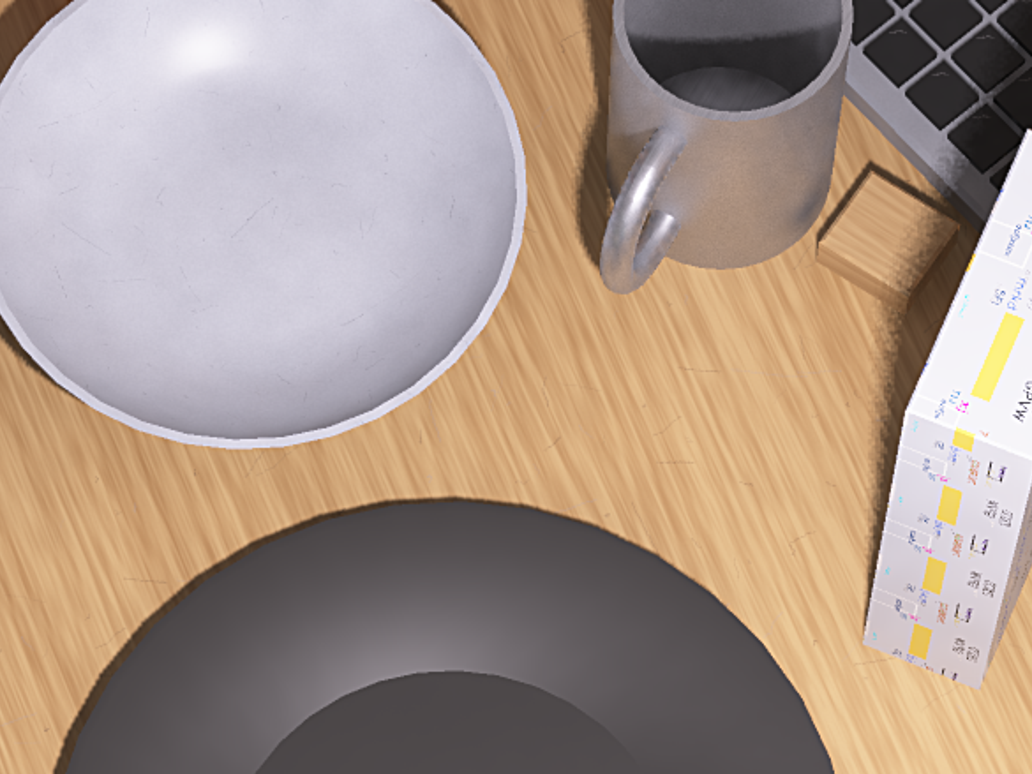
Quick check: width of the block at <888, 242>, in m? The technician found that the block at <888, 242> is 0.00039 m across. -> About 0.03 m, going by the photo. Is 0.00039 m a typo?
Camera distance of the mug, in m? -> 1.59 m
